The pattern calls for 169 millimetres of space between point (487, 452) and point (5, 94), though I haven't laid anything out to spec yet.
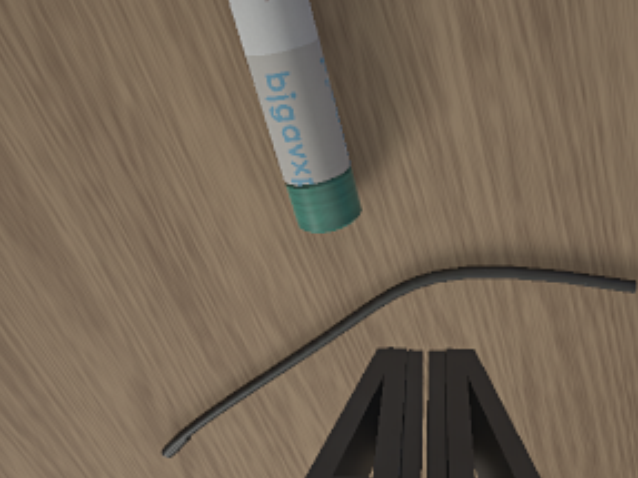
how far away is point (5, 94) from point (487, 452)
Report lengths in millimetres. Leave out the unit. 155
